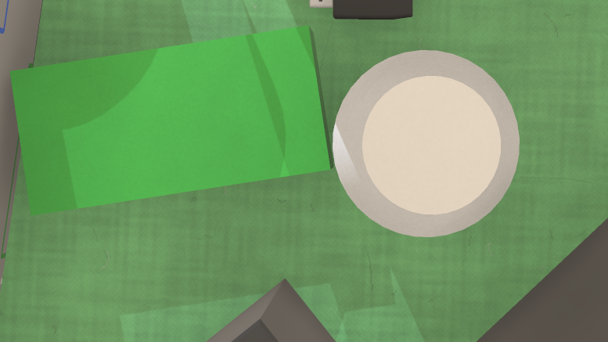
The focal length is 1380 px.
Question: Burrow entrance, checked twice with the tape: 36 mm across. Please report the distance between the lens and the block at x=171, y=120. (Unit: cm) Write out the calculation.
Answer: True size ≈ 4.0 cm
Opposite edges: (160, 47), (182, 191)
Size in the image = √((182 − 160)² + (191 − 47)²) = 146 px
Depth = focal length × true size ÷ size in the image = 1380 × 4.0 ÷ 146 = 37.8 cm
